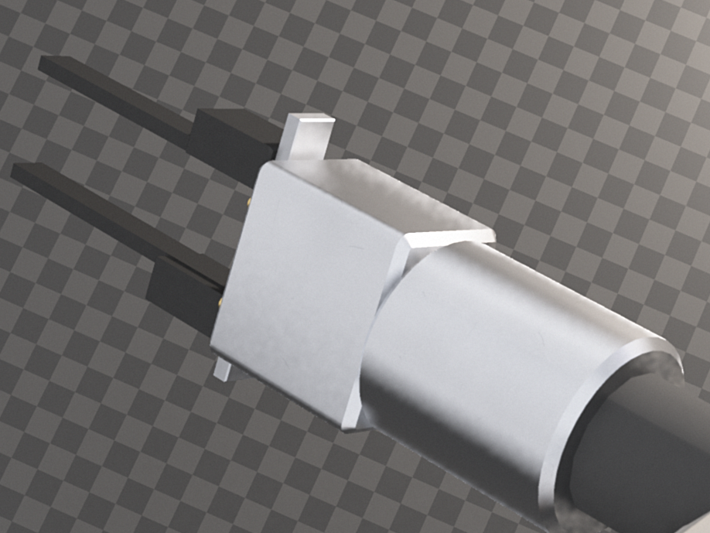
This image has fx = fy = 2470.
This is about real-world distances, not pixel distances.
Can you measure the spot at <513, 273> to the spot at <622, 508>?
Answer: 8.1 centimetres
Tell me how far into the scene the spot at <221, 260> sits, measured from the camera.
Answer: 106.8 centimetres
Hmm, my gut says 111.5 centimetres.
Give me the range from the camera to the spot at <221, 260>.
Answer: 106.8 centimetres
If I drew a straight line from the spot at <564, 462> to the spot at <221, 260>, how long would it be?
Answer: 40.5 centimetres
